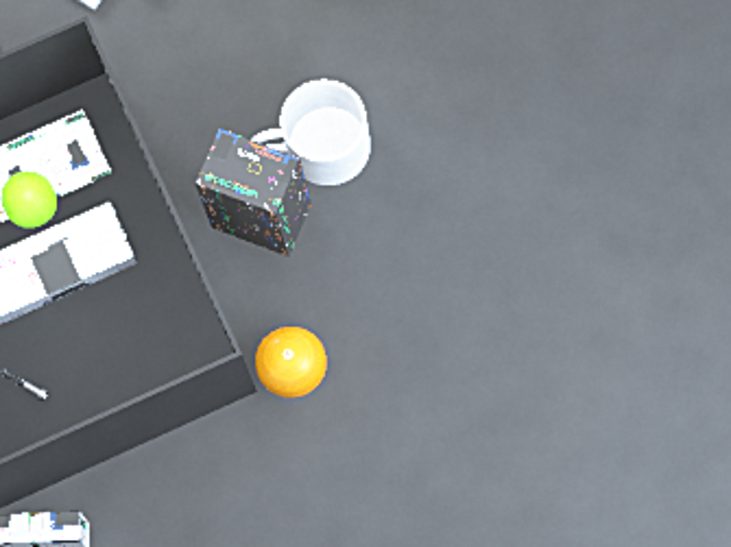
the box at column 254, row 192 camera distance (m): 3.1
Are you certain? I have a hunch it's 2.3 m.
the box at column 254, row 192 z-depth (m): 3.1
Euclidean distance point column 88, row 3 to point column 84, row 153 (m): 0.2
